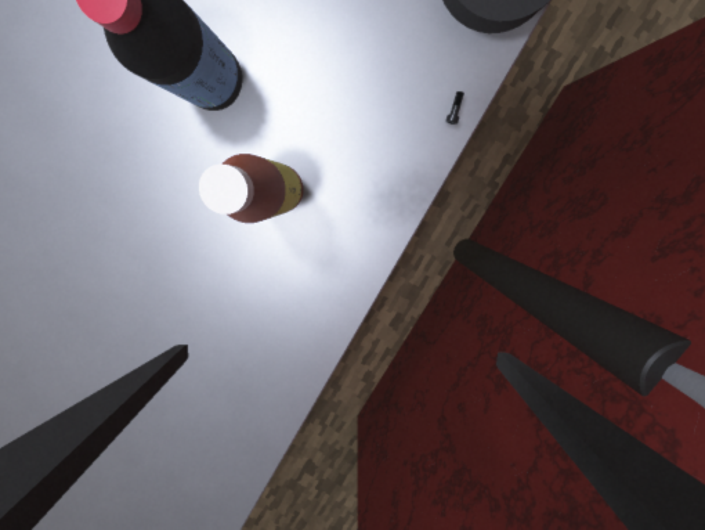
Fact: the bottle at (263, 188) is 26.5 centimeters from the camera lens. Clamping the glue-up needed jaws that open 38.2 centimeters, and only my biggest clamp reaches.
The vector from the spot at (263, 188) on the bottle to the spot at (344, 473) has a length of 161.8 centimeters.
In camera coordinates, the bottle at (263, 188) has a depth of 26.5 centimeters.
